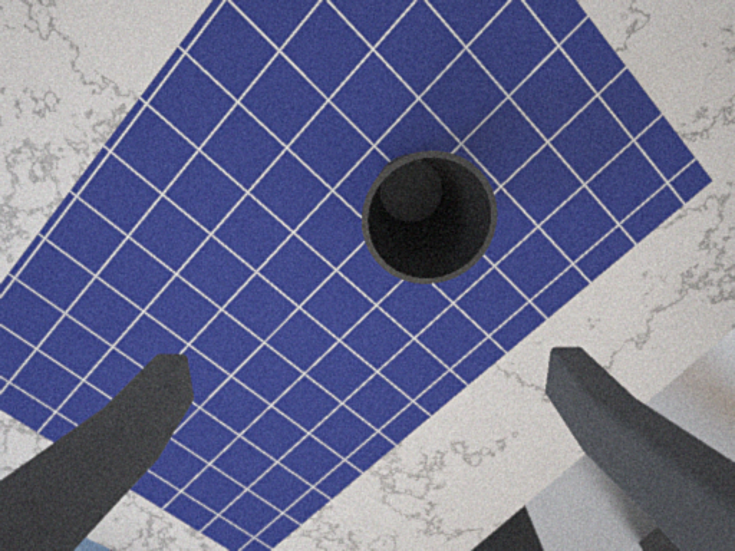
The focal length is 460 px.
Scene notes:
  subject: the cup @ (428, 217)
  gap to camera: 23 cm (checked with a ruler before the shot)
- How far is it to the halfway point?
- 11.5 cm
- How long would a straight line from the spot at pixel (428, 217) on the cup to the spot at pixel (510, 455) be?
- Approximately 16.5 cm
